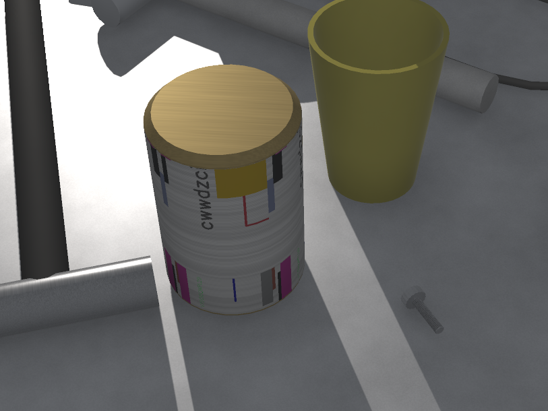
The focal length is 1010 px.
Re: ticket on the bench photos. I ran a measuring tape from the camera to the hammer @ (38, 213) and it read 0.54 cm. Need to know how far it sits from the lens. It looks closer to 0.542 m, so I'd double-check that 0.54 cm.
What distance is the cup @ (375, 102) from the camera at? around 0.513 m
